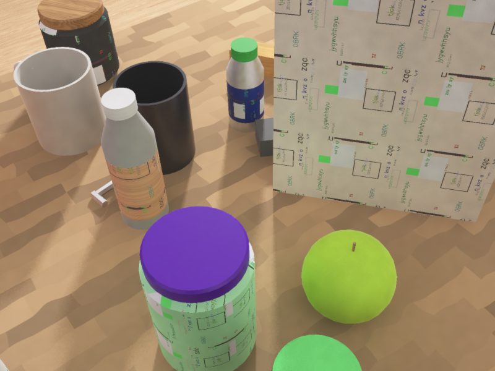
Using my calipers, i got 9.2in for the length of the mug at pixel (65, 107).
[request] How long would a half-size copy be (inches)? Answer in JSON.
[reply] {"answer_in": 4.6}
